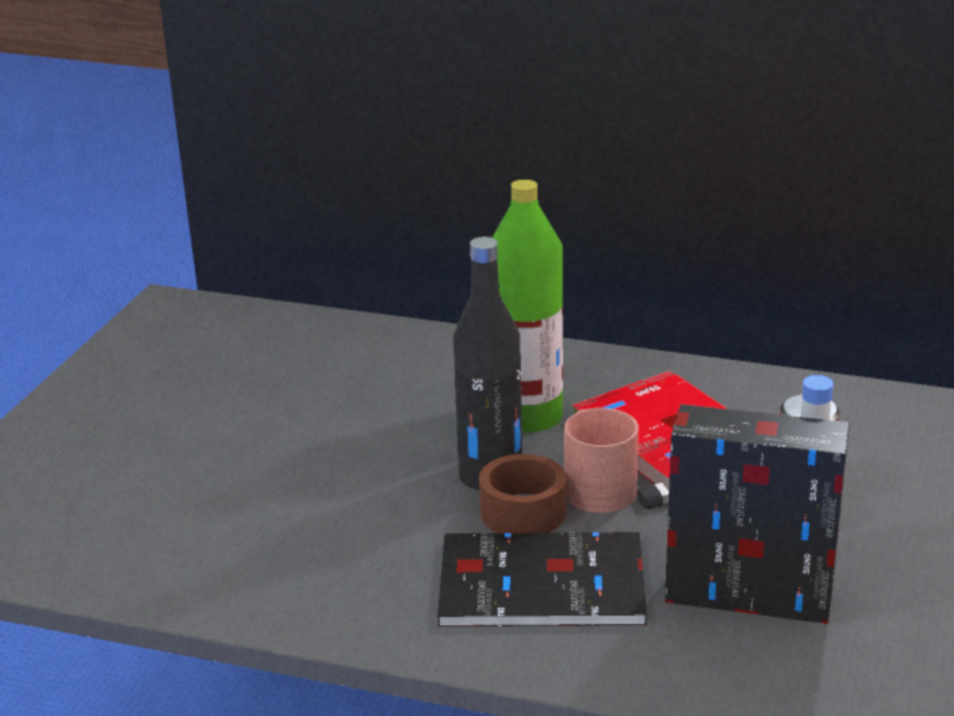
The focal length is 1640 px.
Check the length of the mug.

0.12 m

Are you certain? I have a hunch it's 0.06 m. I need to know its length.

0.12 m

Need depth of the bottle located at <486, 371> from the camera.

1.83 m

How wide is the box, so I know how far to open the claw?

0.17 m

